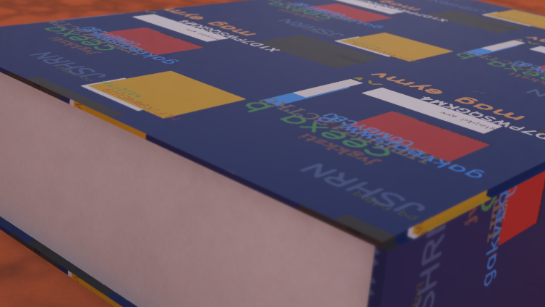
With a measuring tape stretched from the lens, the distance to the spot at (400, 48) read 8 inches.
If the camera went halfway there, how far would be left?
4 inches
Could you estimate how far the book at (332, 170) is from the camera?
around 4.9 inches
